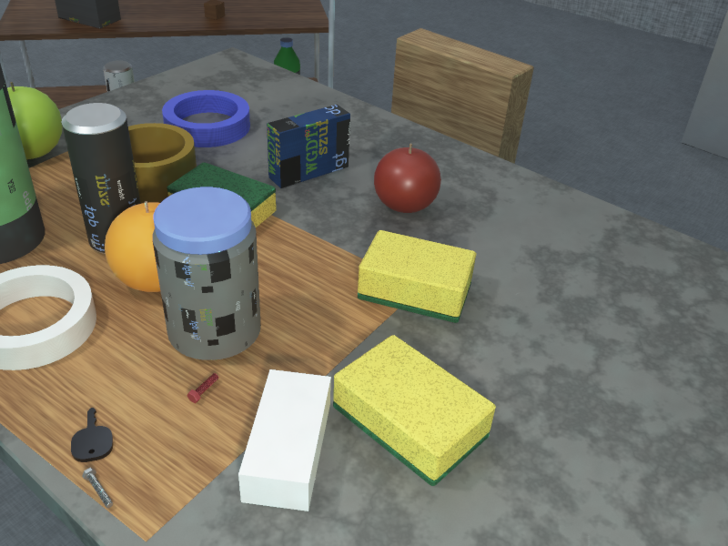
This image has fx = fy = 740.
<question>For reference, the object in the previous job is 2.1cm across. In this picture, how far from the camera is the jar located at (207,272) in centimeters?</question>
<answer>around 53.8cm</answer>
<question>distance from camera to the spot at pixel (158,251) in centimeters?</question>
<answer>around 54.1cm</answer>
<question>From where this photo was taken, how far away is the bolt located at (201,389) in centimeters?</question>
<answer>around 56.7cm</answer>
